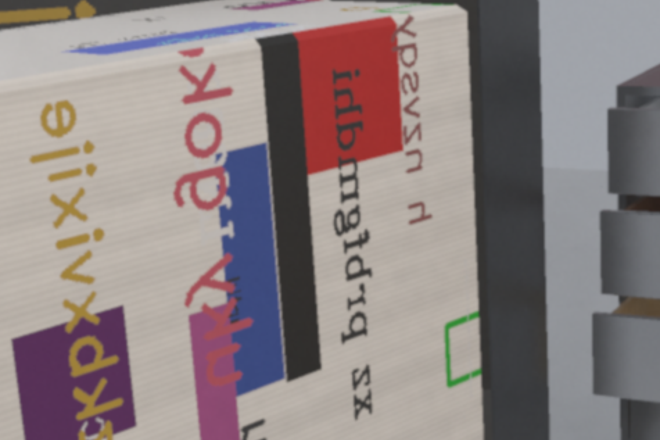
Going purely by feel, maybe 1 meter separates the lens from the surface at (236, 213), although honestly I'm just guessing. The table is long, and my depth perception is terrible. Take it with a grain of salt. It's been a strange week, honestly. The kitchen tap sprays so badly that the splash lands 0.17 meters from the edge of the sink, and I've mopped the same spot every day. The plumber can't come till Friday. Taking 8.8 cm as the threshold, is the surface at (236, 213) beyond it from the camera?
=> yes
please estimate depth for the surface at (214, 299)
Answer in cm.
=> 13.9
